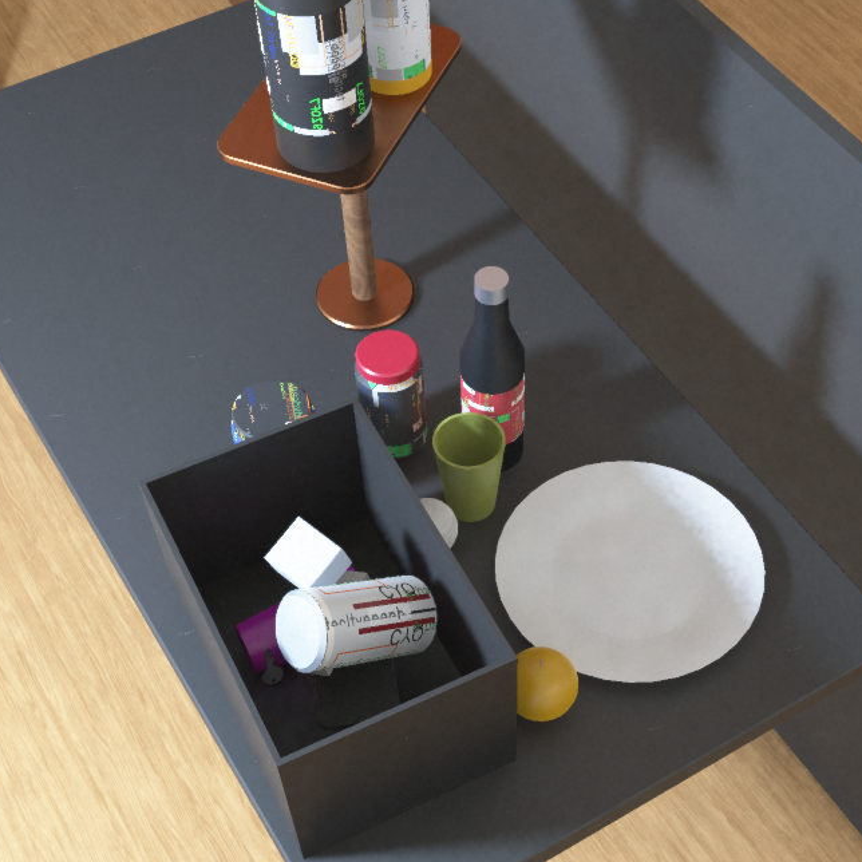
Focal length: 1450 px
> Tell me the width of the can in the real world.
64 mm
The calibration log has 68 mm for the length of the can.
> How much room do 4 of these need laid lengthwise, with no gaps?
272 mm
